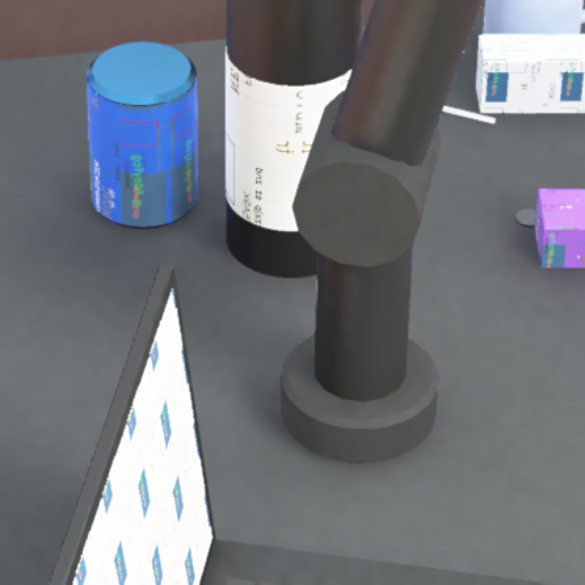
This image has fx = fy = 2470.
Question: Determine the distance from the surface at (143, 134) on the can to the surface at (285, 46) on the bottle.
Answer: Roughly 0.15 m

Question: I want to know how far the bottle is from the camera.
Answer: Roughly 1.55 m

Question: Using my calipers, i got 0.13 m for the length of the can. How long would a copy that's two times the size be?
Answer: 0.26 m

